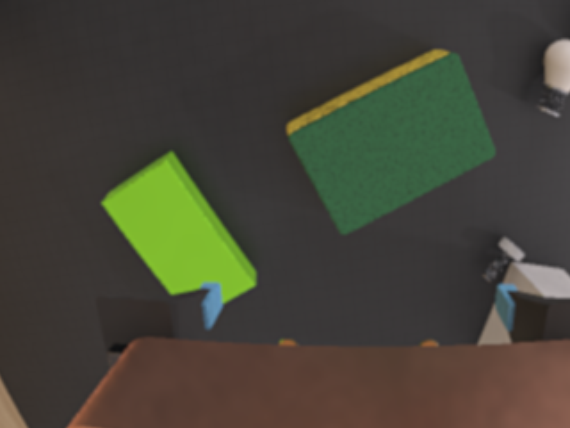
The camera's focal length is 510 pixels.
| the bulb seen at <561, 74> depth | 11 inches |
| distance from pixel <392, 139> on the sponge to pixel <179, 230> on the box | 5 inches |
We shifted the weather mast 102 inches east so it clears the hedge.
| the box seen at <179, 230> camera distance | 12 inches |
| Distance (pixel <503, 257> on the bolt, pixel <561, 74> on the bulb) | 5 inches |
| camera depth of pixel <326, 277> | 13 inches |
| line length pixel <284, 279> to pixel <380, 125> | 5 inches |
